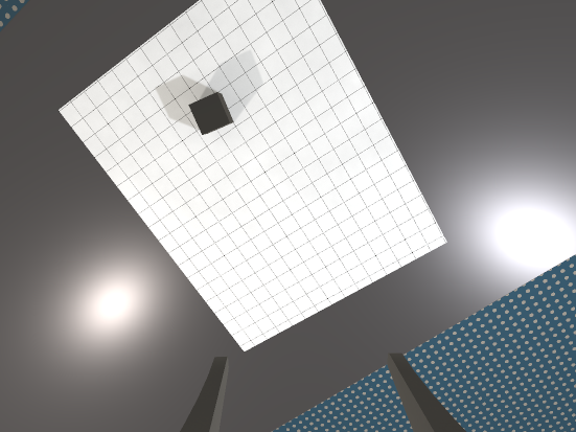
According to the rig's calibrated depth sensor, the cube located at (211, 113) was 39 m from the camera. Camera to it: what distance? About 38.8cm, going by the photo. Is 39 m a typo?
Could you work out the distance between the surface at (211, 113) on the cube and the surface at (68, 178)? ~19.7cm
